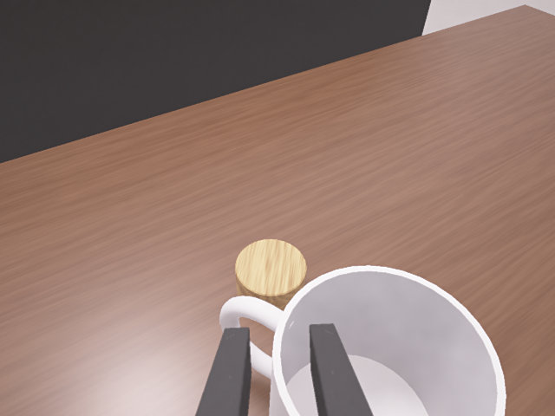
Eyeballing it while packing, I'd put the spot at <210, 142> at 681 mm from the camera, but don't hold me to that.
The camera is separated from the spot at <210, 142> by 416 mm.
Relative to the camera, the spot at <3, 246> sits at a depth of 319 mm.
